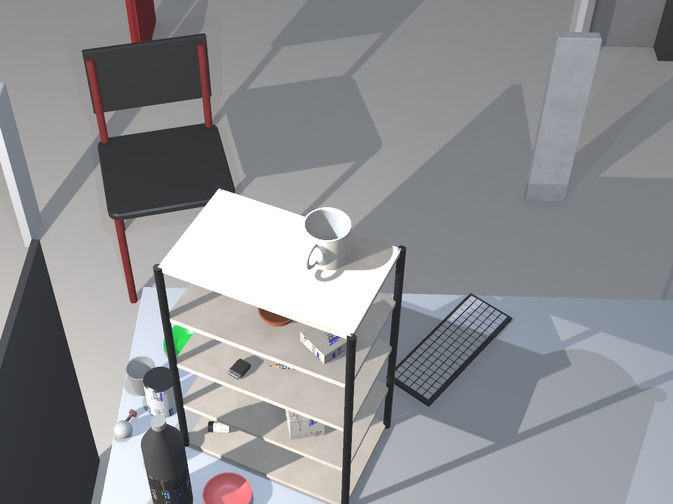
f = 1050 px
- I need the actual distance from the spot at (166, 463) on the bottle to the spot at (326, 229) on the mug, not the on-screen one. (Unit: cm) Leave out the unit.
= 59
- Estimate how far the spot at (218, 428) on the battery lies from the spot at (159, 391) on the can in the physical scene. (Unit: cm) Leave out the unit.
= 16
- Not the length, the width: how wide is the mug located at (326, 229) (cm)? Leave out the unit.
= 9
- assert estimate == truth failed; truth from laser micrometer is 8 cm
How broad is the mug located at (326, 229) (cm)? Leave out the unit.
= 8
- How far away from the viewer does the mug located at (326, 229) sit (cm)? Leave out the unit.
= 189
